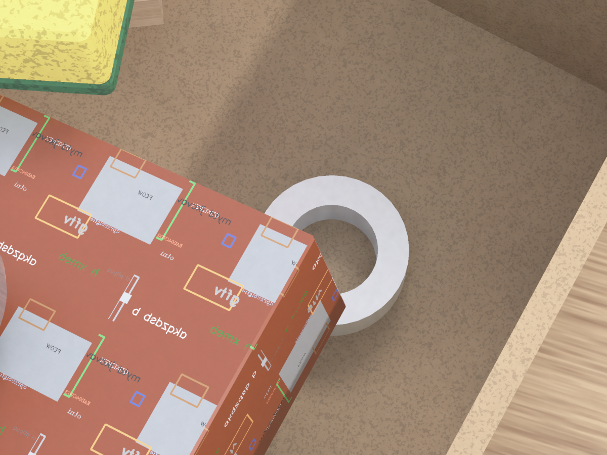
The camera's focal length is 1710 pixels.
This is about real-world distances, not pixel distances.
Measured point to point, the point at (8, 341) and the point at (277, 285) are 8 centimeters apart.
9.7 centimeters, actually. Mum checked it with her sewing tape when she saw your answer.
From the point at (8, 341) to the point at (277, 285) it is 9.7 centimeters.
